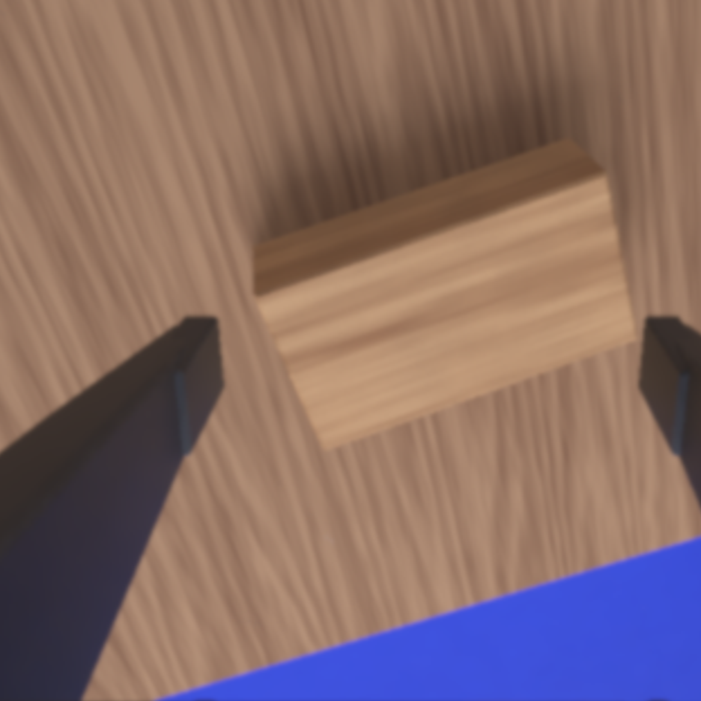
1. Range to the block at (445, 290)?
About 247mm.
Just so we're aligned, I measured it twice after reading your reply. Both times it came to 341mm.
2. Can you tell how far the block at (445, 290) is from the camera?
341mm.
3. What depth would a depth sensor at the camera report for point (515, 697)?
About 2389mm.
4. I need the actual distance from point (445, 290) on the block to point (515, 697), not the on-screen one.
About 2311mm.
